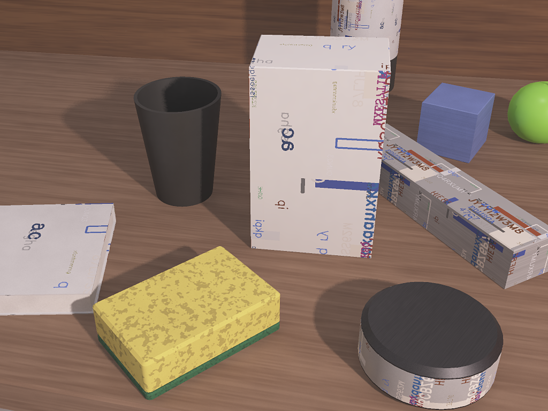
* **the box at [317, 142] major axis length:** 166 millimetres
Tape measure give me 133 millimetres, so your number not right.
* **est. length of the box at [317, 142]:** 133 millimetres
